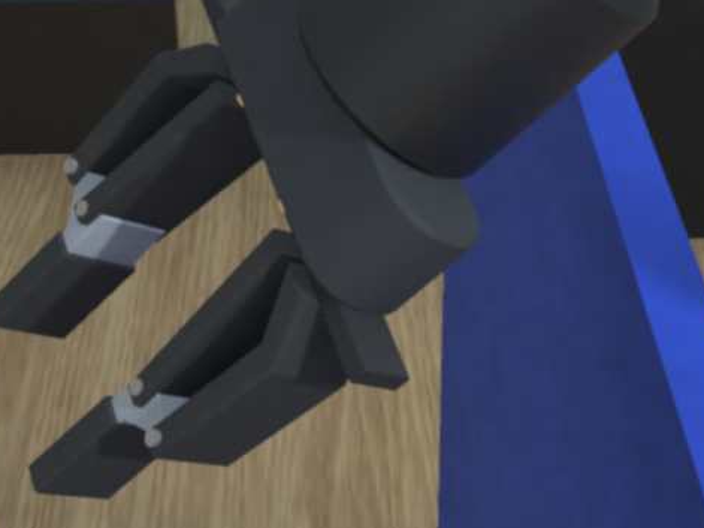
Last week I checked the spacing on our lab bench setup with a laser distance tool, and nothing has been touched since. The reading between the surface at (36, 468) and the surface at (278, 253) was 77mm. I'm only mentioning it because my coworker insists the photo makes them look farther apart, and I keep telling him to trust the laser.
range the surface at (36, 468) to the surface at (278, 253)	77mm.
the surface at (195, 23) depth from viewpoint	2260mm.
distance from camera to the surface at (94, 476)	317mm.
